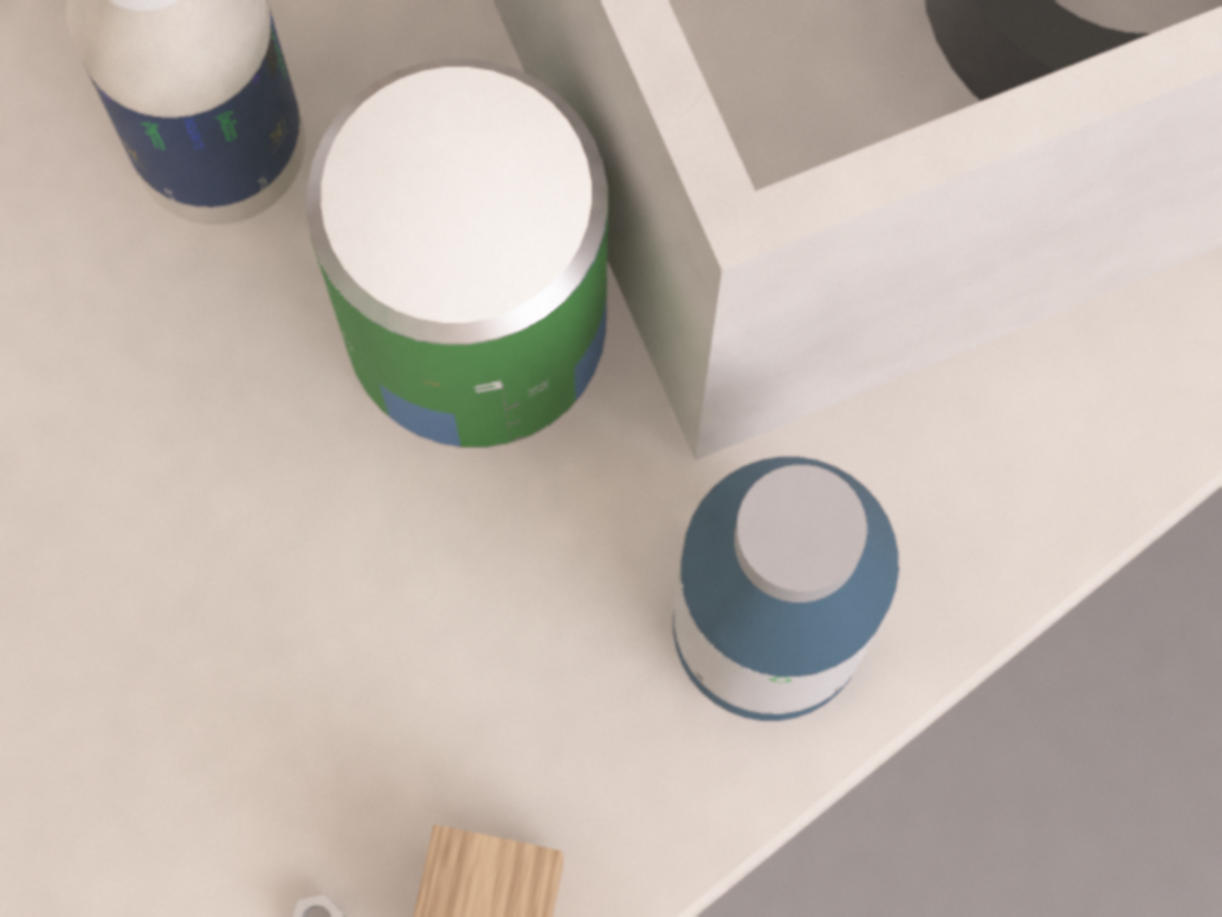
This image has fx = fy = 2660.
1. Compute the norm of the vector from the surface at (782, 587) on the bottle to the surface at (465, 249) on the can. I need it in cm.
11.5 centimeters
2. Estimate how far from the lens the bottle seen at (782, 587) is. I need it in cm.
61.3 centimeters
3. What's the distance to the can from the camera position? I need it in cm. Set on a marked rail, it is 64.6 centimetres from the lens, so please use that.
64.6 centimeters
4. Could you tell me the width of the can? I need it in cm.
7.1 centimeters
